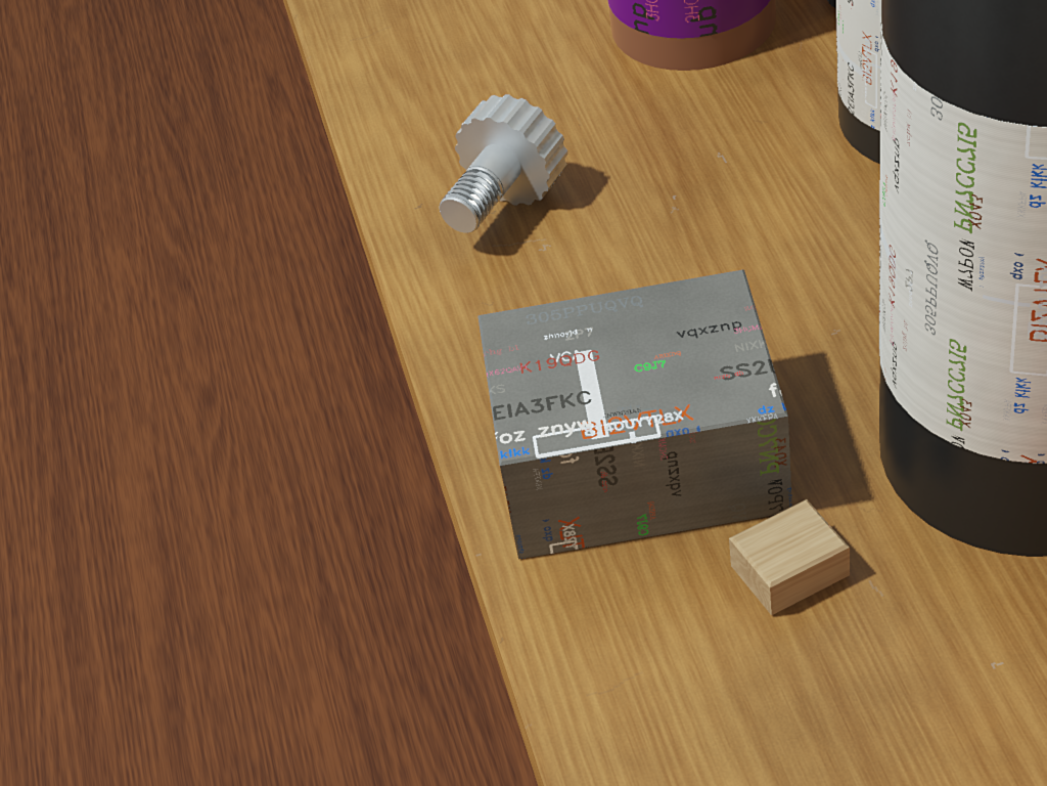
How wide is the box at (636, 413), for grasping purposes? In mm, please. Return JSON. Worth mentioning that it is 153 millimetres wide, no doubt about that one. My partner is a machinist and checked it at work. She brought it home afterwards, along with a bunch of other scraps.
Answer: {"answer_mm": 153}
